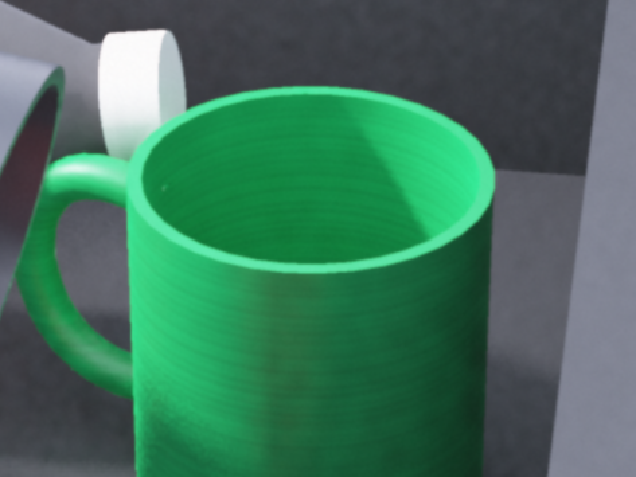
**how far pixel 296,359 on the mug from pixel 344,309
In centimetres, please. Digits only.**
1.5

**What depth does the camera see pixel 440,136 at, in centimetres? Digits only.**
62.7

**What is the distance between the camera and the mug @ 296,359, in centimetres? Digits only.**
58.6

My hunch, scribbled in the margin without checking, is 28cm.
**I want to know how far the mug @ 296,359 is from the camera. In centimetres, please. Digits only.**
58.6

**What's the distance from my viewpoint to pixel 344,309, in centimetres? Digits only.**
58

